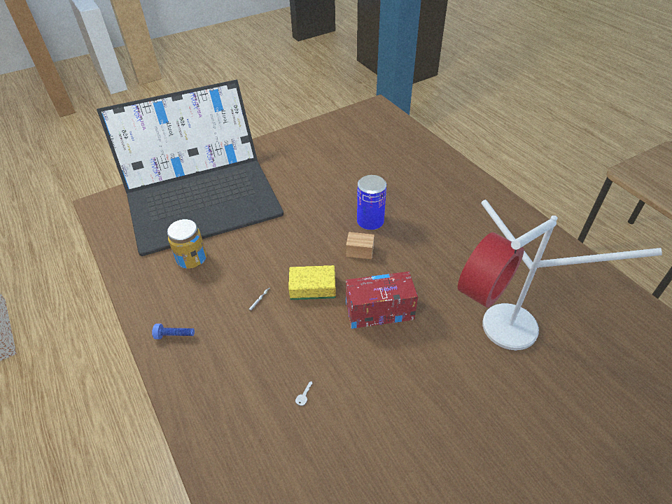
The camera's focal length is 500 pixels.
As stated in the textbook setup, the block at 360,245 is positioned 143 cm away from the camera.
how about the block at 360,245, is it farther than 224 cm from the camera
No

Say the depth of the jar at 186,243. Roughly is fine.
Around 137 cm

